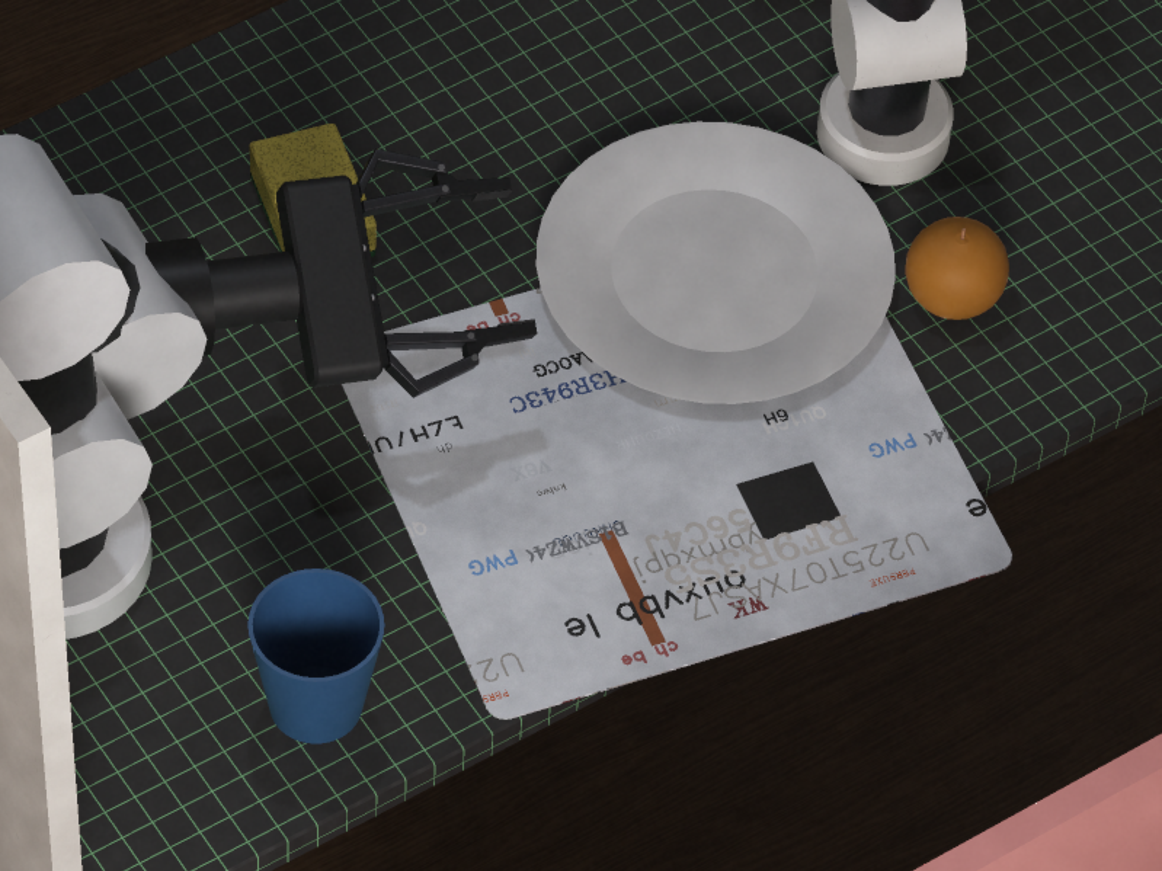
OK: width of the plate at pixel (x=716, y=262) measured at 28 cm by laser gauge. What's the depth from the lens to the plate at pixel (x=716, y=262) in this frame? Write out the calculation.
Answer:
True span = 28.0 cm (as stated)
Edge pixels: (537, 263), (893, 263)
Span in pixels = 893 - 537 = 356 px
Focal length ≈ 4850 px
Distance from the camera = focal length * true span / span in pixels = 4850 * 28.0 / 356 = 381.5 cm
